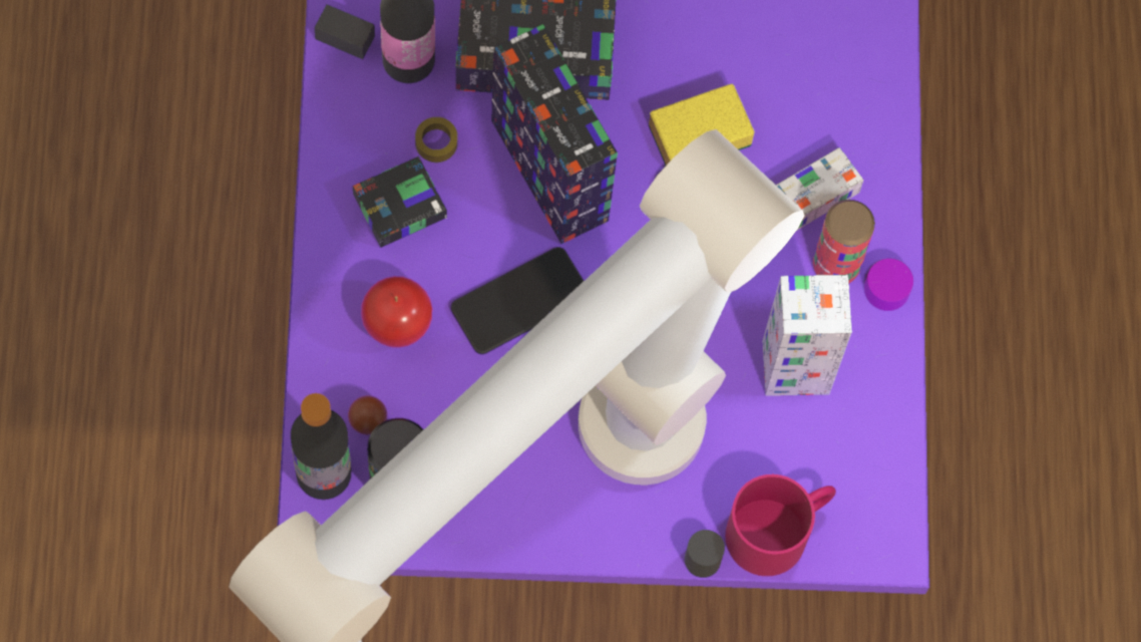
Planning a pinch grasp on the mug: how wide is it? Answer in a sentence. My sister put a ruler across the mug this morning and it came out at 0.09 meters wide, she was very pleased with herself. That's given as 0.09 meters.
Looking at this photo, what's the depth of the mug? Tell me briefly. 3.47 meters from the camera.
